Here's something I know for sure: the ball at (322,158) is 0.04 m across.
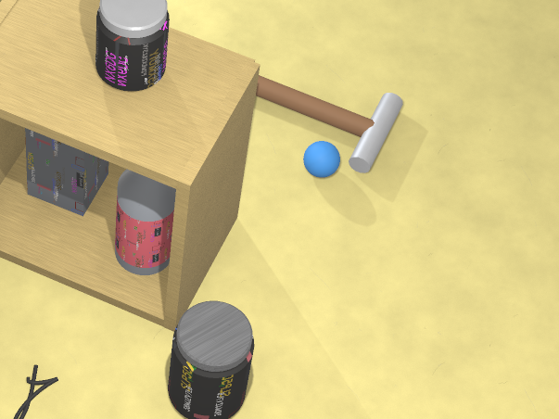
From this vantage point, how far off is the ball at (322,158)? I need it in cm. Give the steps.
Actual size: about 4.0 cm (from the question)
Endpoints: (303, 159), (339, 159)
Size in pixels = 339 - 303 = 36 px
Focal length: about 1600 px
Distance from the camera = focal length * actual size / size in pixels = 1600 * 4.0 / 36 = 177.8 cm
